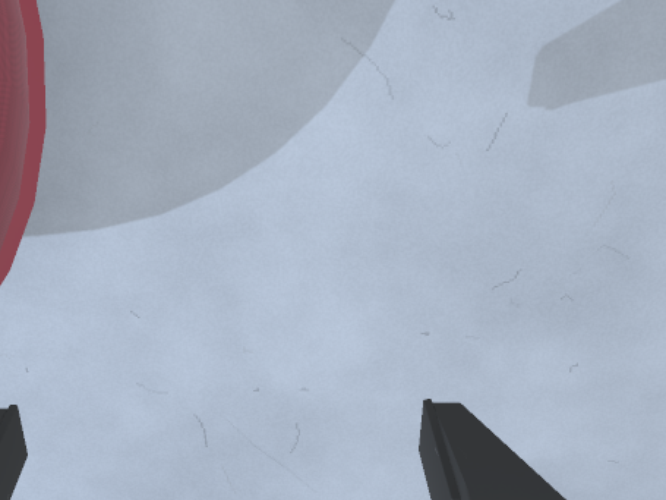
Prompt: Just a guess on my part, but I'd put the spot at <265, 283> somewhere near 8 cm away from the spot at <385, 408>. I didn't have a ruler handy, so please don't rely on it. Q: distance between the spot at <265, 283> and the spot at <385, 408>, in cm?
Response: approximately 5 cm

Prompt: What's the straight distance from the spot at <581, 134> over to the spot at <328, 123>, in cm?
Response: approximately 6 cm

